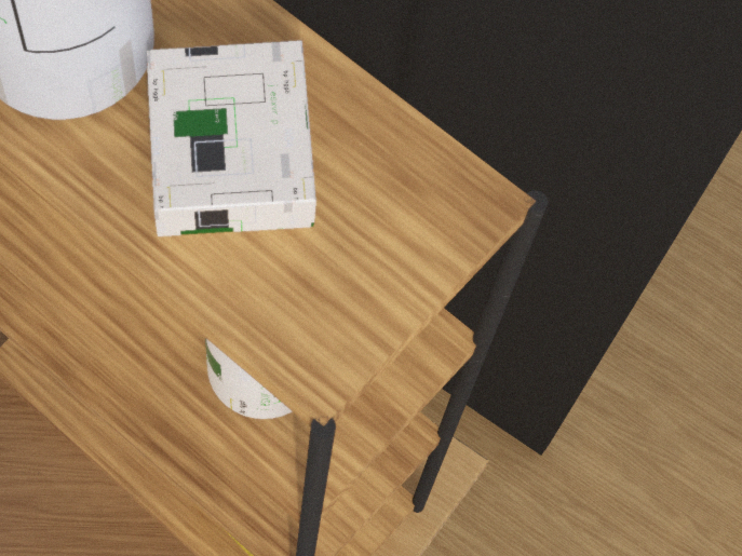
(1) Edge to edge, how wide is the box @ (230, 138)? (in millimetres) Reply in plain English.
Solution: It's about 73 mm across.
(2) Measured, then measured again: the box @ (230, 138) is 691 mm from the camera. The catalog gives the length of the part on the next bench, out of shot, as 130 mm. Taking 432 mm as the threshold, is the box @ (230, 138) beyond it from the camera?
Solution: Yes.
